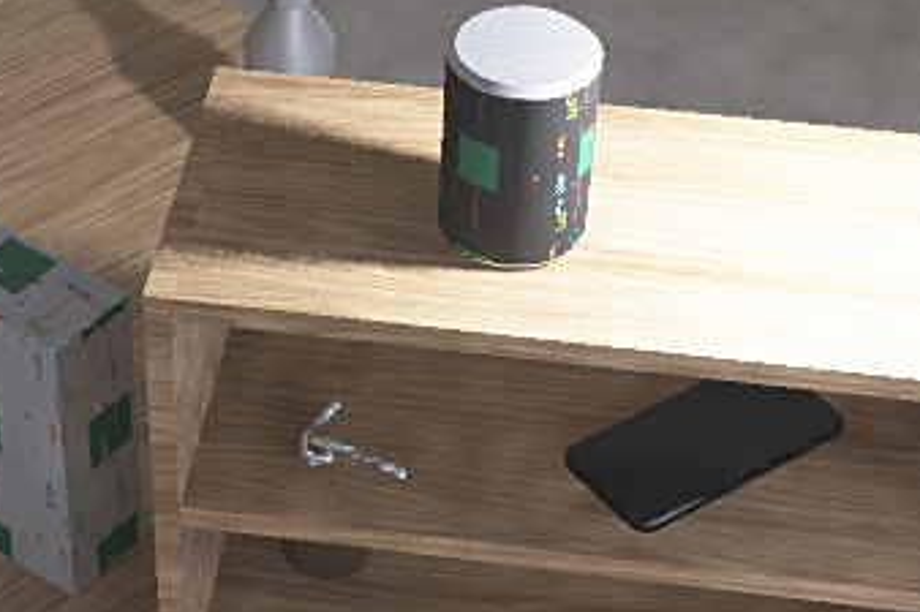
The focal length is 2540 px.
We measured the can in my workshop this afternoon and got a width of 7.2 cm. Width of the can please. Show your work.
True span ≈ 7.2 cm, as given
Answer: 7.2 cm
